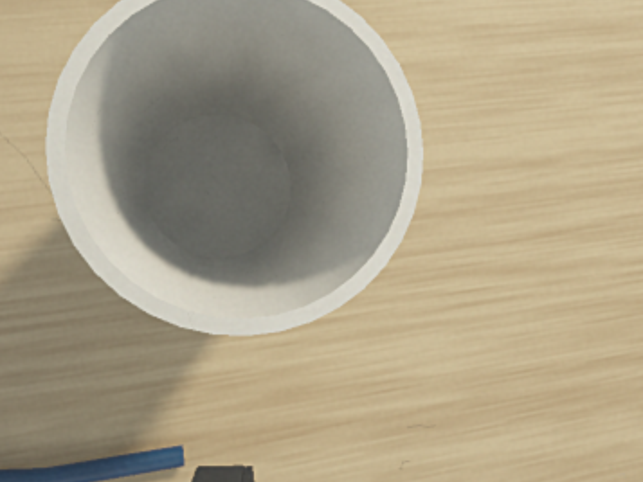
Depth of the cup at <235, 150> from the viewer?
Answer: 241 mm
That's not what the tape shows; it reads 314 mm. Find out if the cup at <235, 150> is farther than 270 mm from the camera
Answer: Yes
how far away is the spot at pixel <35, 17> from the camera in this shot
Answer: 308 mm
